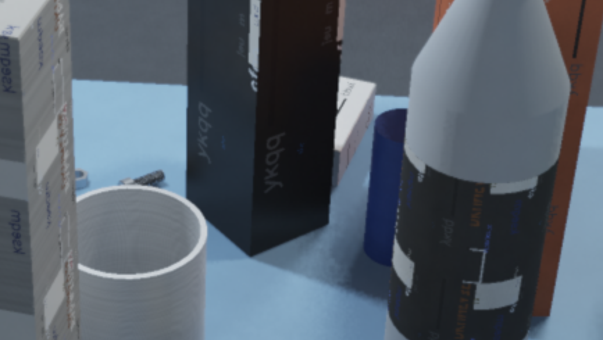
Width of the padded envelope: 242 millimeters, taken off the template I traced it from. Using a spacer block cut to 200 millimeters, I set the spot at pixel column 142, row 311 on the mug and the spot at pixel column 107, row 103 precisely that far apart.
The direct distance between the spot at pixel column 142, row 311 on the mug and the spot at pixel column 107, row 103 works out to 200 millimeters.
